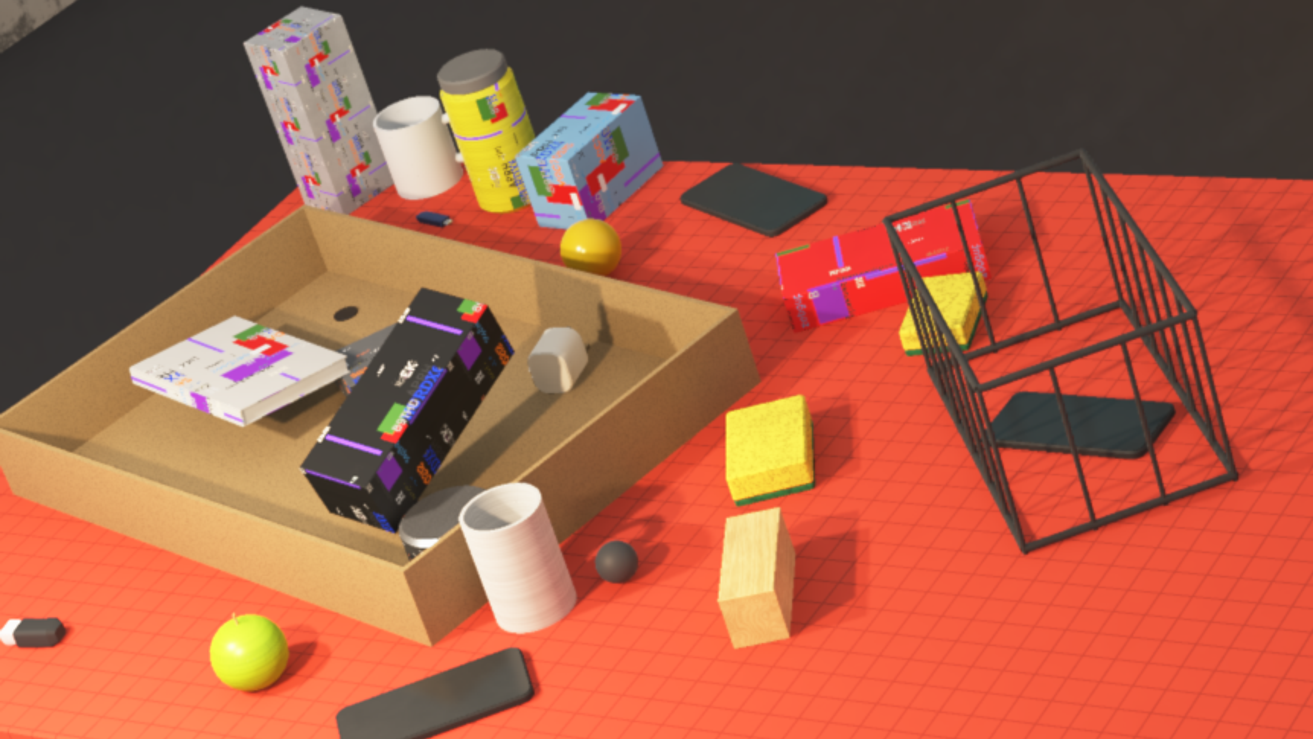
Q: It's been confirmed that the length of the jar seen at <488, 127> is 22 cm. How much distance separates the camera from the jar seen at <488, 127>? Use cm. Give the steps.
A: True size = 22.0 cm (from the question)
Edge pixels: (465, 53), (521, 209)
Size in the image = sqrt((521 - 465)**2 + (209 - 53)**2) = 166 px
Focal length ~ 3610 px
Depth = focal length * true size / size in the image = 3610 * 22.0 / 166 = 478.4 cm
